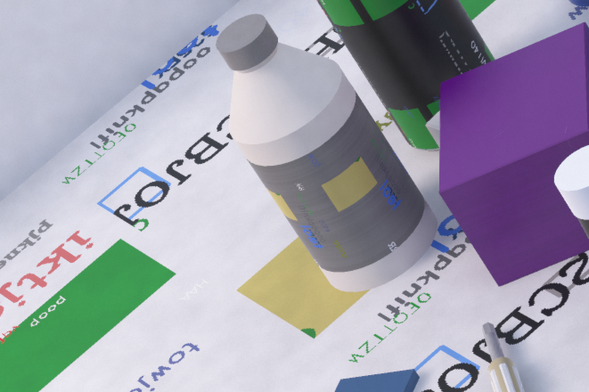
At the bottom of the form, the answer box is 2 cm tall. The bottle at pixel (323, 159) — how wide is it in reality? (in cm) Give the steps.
Depth ~ 217.7 cm
Opposite edges: (262, 183), (369, 114)
Size in the image = sqrt((369 - 262)**2 + (183 - 114)**2) = 127 px
Focal length ~ 4120 px
Real size = depth * size in the image / focal length = 217.7 * 127 / 4120 = 6.7 cm
